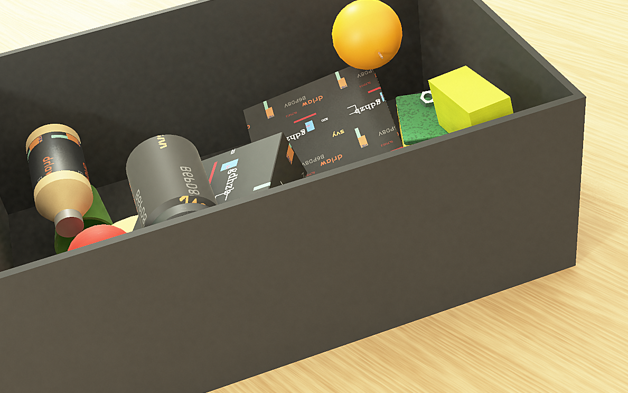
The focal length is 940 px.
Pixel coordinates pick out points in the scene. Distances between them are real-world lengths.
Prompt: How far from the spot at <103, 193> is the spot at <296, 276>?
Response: 42.4 centimetres

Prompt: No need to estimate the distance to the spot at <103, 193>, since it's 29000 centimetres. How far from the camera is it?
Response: It looks closer to 122.4 centimetres, so I'd double-check that 29000 centimetres.

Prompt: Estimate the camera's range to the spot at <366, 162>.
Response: 84.7 centimetres

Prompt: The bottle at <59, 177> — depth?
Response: 103.1 centimetres

